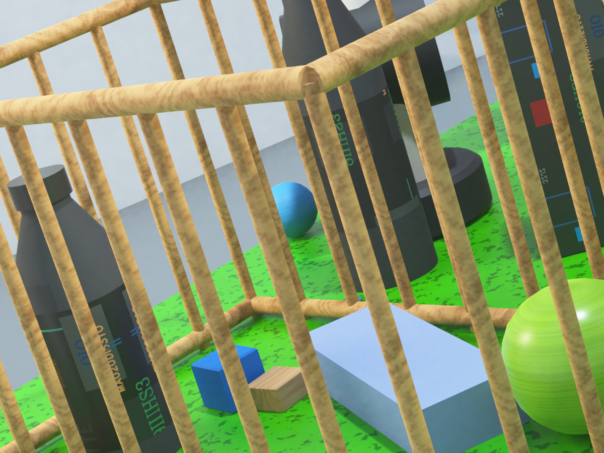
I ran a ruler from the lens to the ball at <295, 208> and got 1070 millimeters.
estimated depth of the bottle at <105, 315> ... 754 millimeters
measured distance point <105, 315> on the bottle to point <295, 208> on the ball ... 334 millimeters
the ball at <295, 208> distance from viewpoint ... 1070 millimeters
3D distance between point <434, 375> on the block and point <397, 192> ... 226 millimeters
